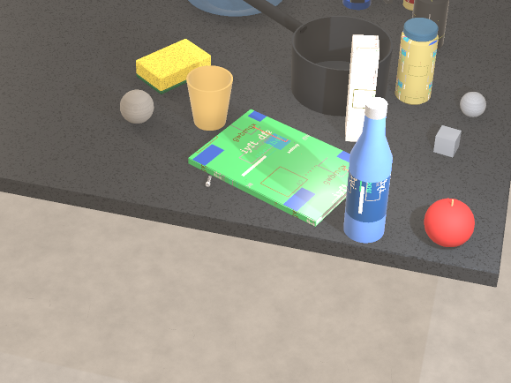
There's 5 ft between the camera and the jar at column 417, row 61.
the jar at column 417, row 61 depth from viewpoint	5 ft
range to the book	5 ft
